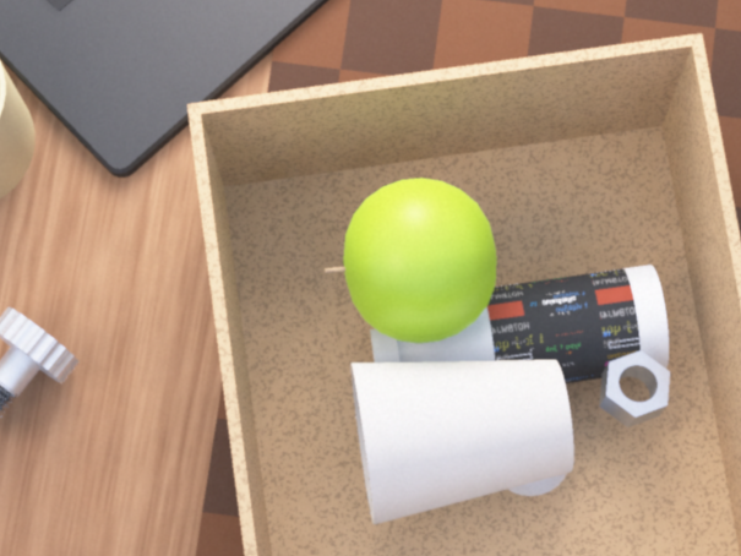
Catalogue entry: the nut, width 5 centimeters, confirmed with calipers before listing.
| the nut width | 5 centimeters |
